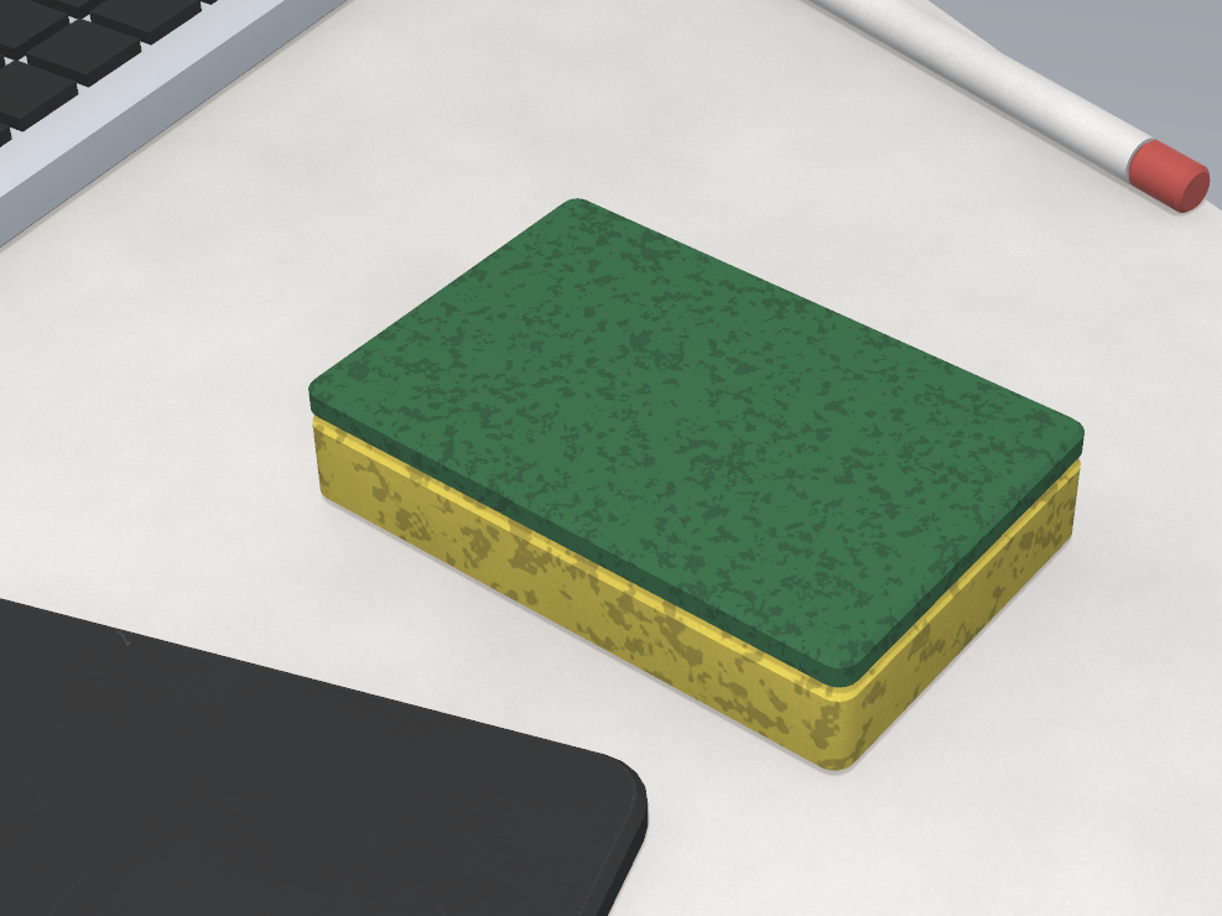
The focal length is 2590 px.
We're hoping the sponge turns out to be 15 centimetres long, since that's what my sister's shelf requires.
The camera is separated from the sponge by 41 centimetres.
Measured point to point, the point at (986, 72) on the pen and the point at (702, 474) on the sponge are 16 centimetres apart.
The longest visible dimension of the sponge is 11 centimetres.
